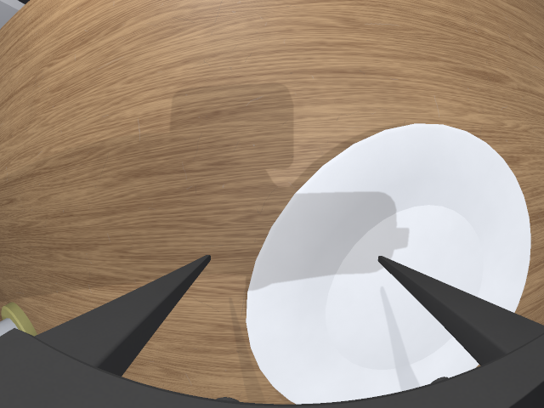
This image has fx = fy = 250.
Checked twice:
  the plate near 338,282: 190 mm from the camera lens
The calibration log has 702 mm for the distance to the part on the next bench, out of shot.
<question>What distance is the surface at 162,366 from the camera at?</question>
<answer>That's 216 mm.</answer>
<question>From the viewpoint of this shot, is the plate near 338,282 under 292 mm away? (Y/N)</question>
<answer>Y</answer>
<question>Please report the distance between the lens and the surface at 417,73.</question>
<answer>Depth: 171 mm.</answer>
